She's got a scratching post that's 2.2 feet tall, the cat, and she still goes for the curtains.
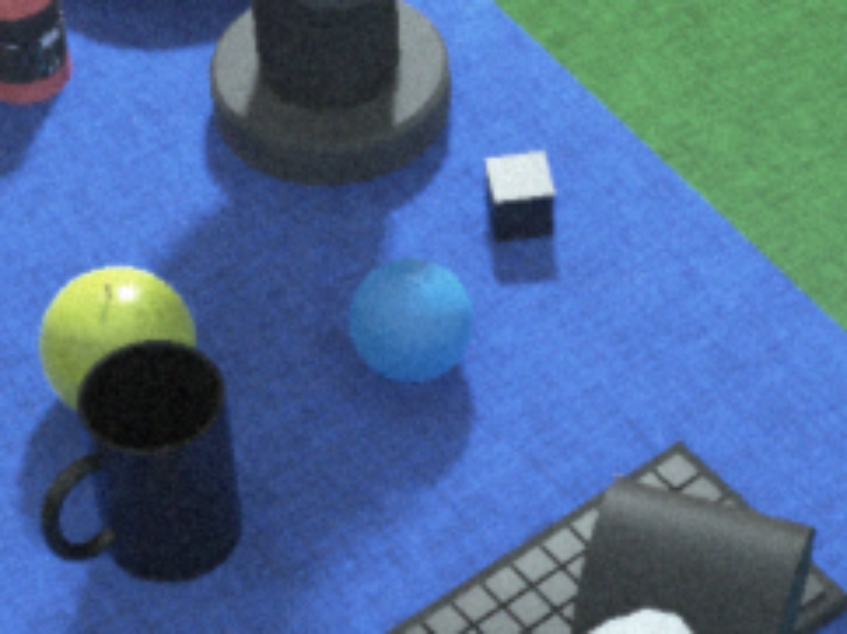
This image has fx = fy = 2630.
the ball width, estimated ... 0.2 feet
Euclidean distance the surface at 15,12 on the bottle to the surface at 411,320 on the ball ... 1.1 feet
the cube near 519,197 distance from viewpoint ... 4.8 feet
